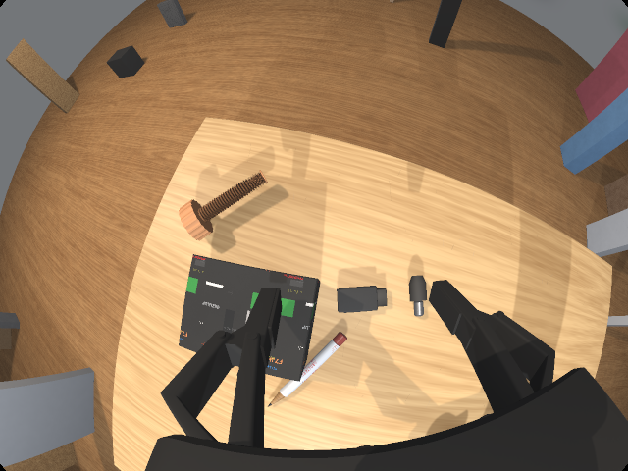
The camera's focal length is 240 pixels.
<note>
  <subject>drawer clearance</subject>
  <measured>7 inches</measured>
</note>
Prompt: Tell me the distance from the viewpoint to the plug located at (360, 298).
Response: The depth of the plug located at (360, 298) is 8 inches.

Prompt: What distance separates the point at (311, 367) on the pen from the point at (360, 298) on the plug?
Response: Taking depth into account, the point at (311, 367) on the pen and the point at (360, 298) on the plug are 3 inches apart.

